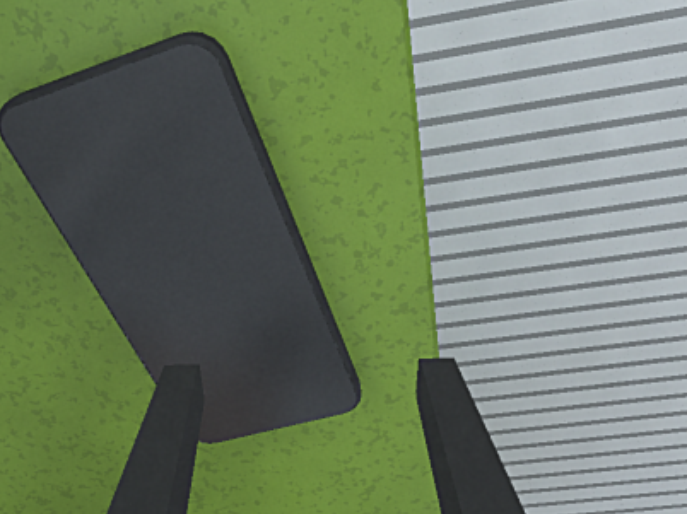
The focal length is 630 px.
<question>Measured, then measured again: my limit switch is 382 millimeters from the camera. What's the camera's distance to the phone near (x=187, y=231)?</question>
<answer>Maybe 202 millimeters.</answer>
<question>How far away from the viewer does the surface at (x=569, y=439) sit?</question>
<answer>Somewhere near 1599 millimeters.</answer>
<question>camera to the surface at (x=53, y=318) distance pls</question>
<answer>The camera is 230 millimeters from the surface at (x=53, y=318).</answer>
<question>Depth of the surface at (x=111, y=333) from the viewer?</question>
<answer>That's 234 millimeters.</answer>
